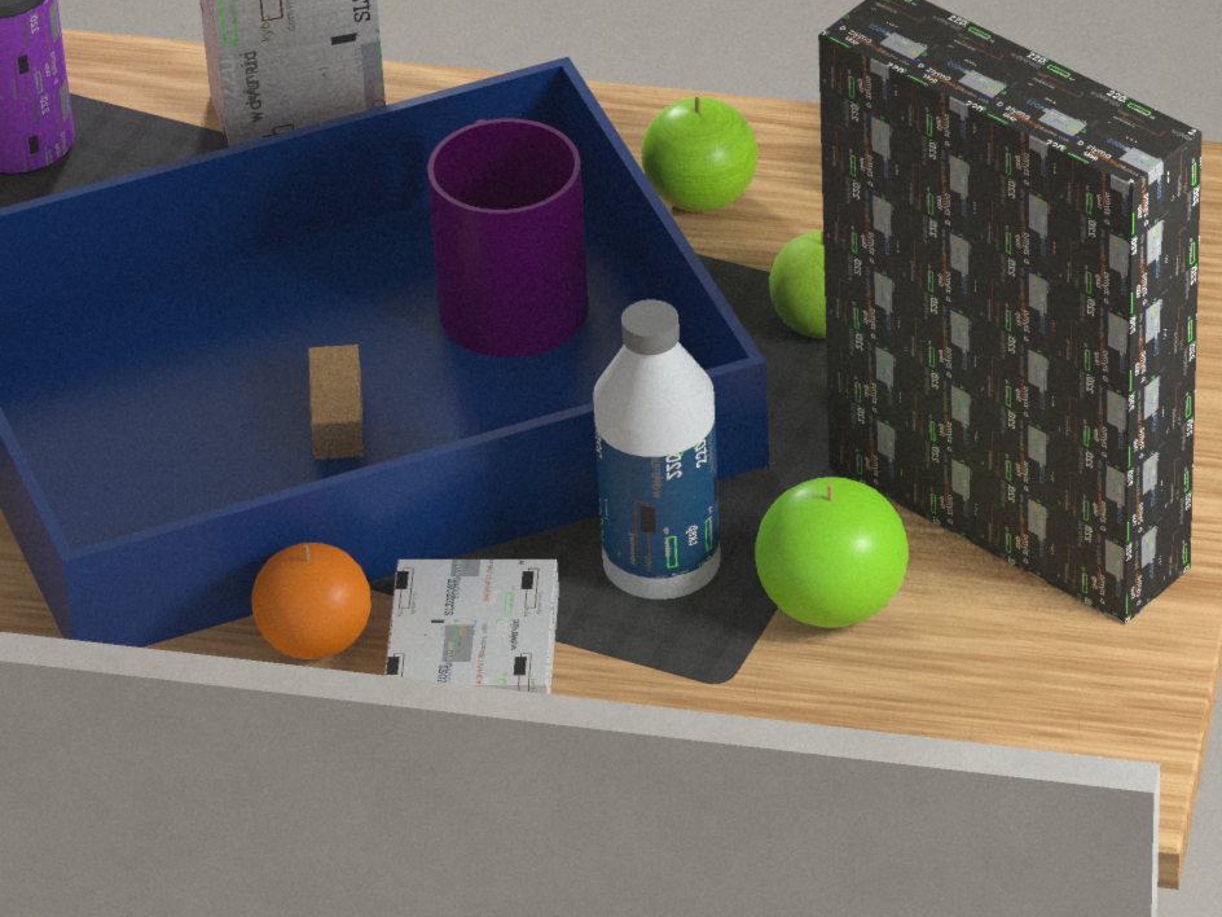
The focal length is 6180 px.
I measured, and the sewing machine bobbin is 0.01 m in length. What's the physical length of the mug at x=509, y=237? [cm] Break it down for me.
Depth ≈ 348.0 cm
Edges: (501, 119), (515, 356)
Size in pixels = sqrt((515 - 501)^2 + (356 - 119)^2) = 237 px
True size = depth * size in pixels / focal length = 348.0 * 237 / 6180 = 13.3 cm
